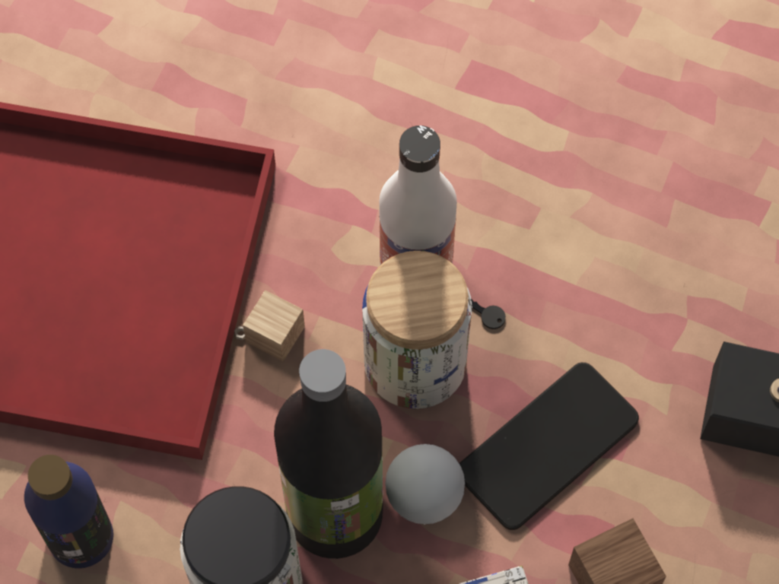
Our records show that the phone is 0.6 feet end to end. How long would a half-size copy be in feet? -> 0.3
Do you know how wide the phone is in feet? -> 0.3
